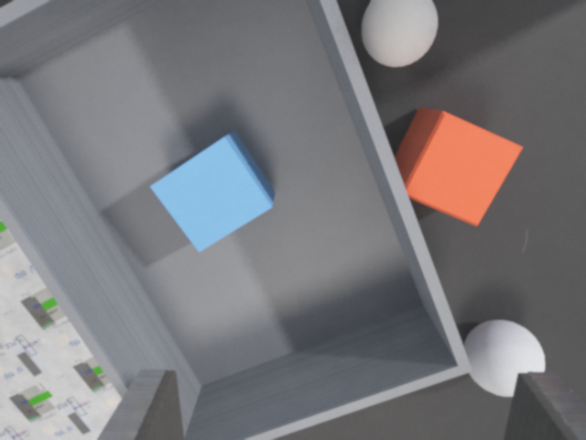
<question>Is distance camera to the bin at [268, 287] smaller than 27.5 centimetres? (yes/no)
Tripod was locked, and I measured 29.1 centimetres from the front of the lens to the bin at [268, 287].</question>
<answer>No</answer>
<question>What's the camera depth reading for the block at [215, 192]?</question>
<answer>23.4 centimetres</answer>
